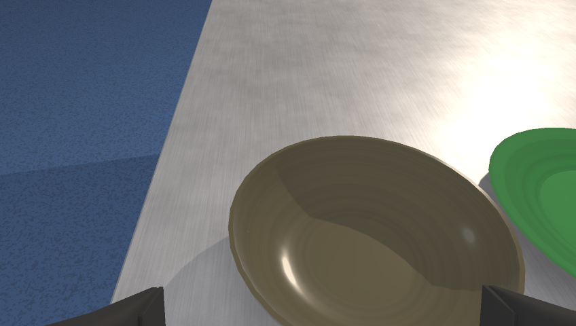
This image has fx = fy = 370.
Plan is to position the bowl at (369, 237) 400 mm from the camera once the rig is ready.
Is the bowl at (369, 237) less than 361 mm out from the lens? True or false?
true
